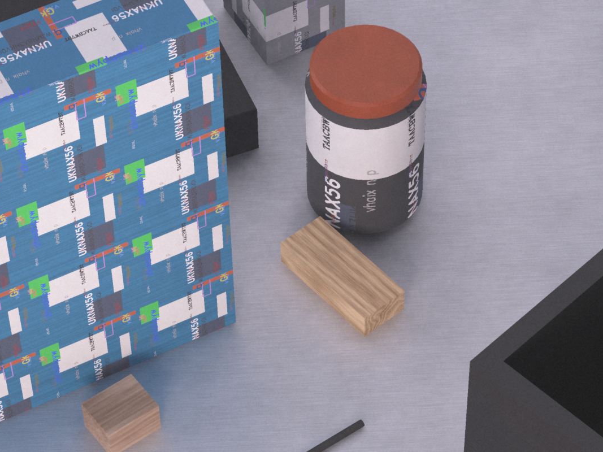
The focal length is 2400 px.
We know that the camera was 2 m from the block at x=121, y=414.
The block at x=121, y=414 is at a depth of 2 m.
